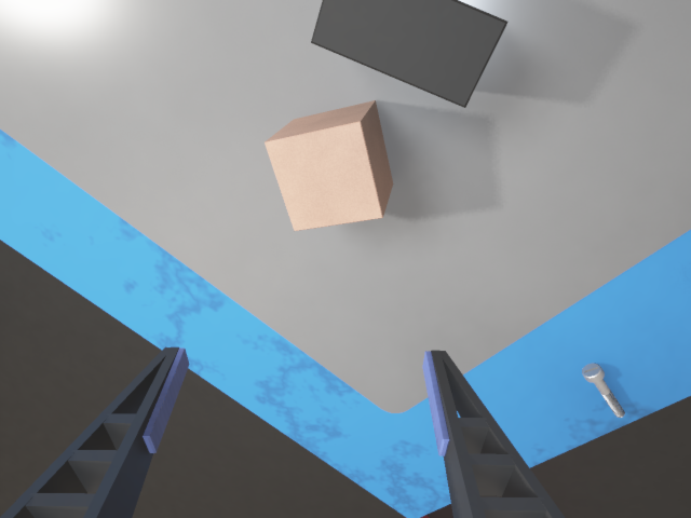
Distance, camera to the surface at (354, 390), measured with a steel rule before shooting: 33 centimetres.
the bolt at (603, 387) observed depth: 27.3 centimetres
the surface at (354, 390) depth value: 33 centimetres
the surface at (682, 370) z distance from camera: 26.6 centimetres
